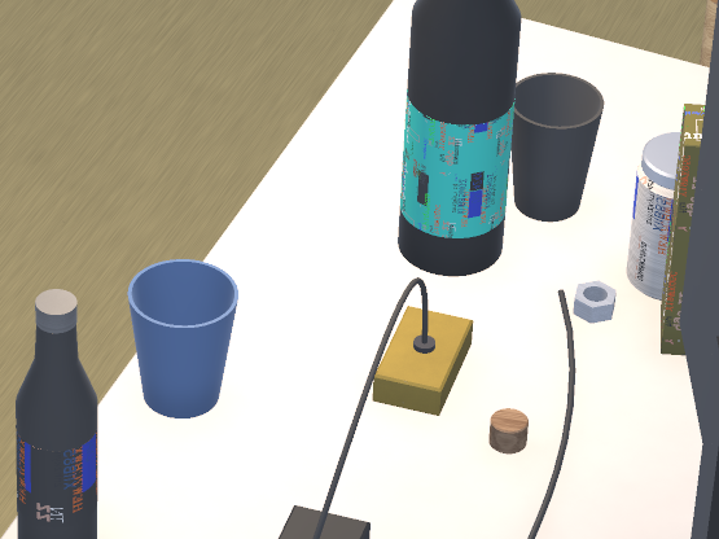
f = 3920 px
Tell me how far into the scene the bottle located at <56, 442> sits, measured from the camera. 2.87 m.
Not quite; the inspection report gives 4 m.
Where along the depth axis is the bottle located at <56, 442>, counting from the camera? 4 m.
